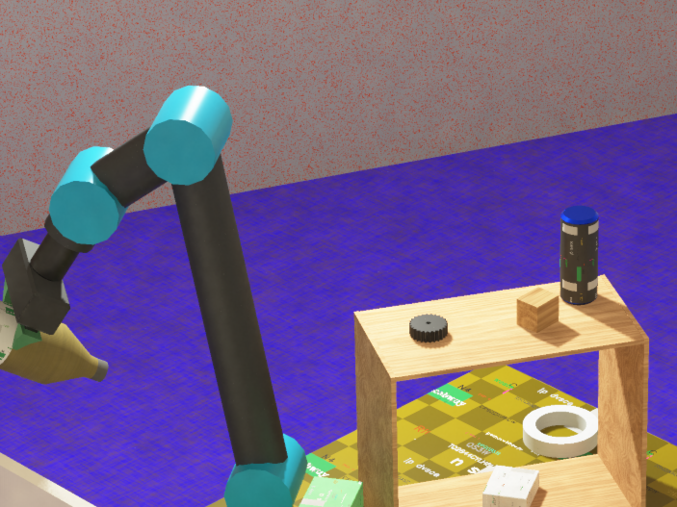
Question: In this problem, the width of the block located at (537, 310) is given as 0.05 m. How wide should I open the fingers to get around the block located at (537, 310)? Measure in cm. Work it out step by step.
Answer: Actual size = 5.0 cm (your figure)
Answer: 5.0 cm
